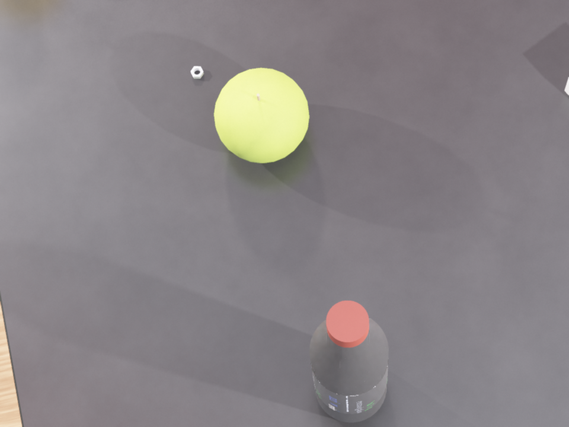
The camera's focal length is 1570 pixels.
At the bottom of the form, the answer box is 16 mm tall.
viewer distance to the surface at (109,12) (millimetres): 1436
